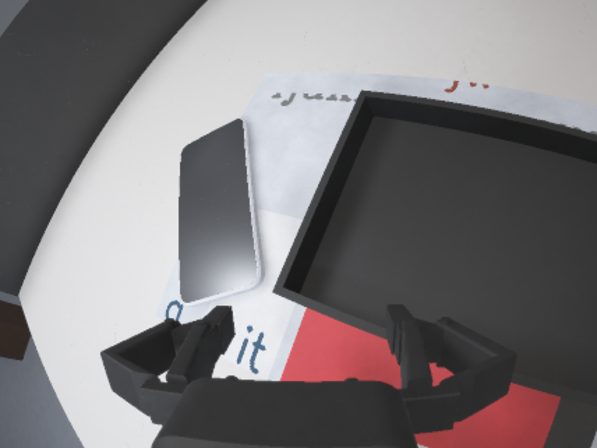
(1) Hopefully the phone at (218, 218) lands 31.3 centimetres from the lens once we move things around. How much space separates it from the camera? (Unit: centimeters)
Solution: 26.8 centimetres
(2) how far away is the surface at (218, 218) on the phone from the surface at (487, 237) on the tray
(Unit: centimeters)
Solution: 19.2 centimetres
